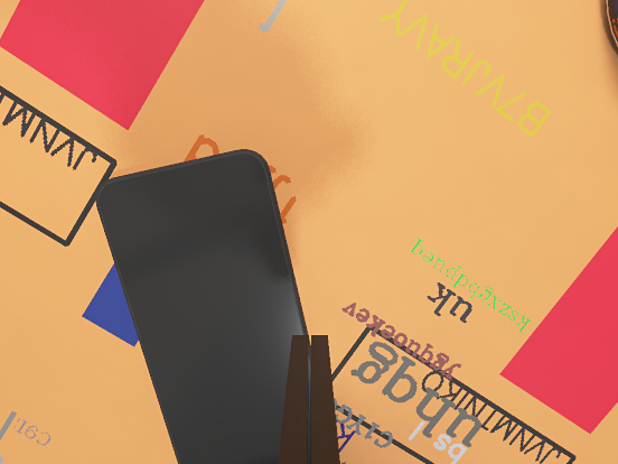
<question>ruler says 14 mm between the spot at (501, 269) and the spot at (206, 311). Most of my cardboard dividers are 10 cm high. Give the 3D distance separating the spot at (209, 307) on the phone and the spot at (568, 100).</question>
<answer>~18 cm</answer>
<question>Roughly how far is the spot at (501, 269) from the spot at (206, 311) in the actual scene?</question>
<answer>About 14 cm, going by the photo. Is 14 mm a typo?</answer>
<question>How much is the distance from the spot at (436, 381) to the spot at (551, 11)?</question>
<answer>Roughly 17 cm in a straight line.</answer>
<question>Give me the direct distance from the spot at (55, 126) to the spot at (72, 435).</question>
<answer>I'd say 15 cm.</answer>
